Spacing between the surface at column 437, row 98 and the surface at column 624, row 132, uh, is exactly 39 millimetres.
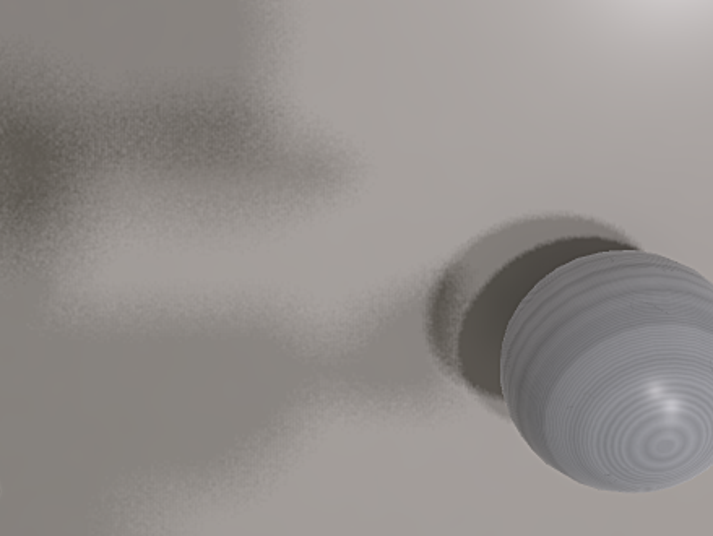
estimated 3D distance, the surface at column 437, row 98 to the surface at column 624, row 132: 39 millimetres.
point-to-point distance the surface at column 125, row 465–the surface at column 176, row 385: 28 millimetres.
